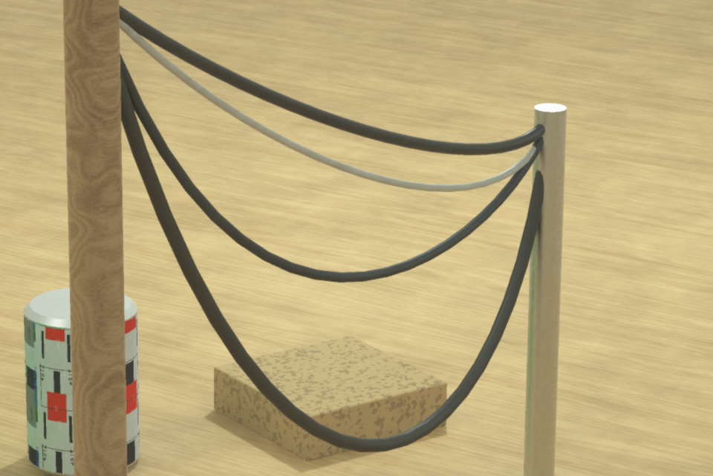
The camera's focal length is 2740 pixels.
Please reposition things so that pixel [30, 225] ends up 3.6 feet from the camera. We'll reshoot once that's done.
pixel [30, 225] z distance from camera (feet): 7.6
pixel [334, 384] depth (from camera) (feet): 6.1
